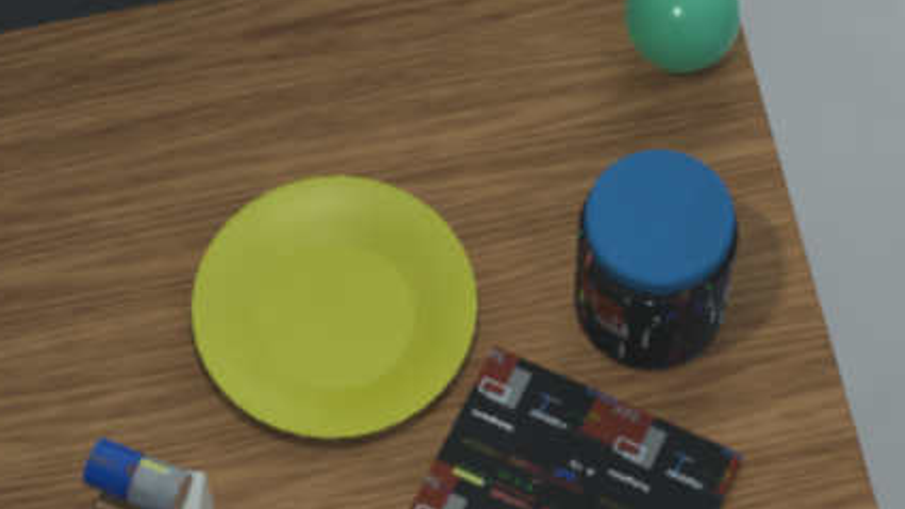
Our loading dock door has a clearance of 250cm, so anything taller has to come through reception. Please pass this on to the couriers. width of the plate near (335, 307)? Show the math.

Depth: about 154.0 cm
Edges: (192, 307), (475, 307)
Apparent size = 475 - 192 = 283 px
Focal length: about 2760 px
Physical size = depth * apparent size / focal length = 154.0 * 283 / 2760 = 15.8 cm
